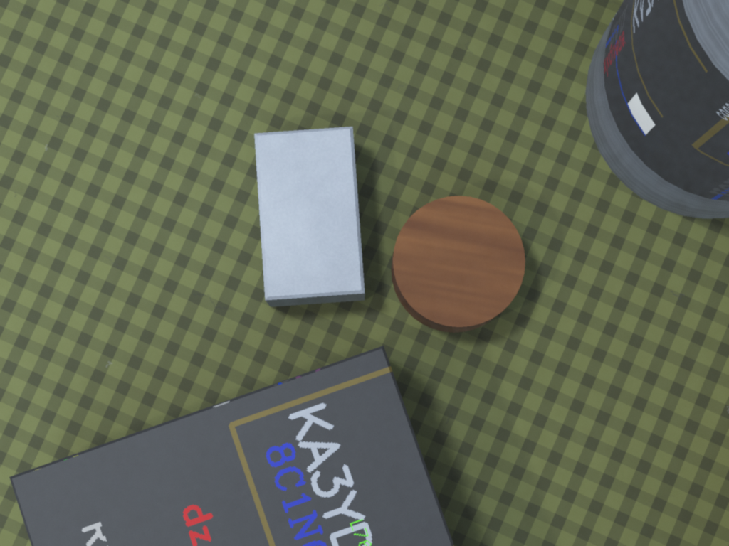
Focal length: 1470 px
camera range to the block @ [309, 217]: 495 millimeters
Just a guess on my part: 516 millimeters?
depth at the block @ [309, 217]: 495 millimeters
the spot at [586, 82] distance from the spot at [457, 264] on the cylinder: 90 millimeters
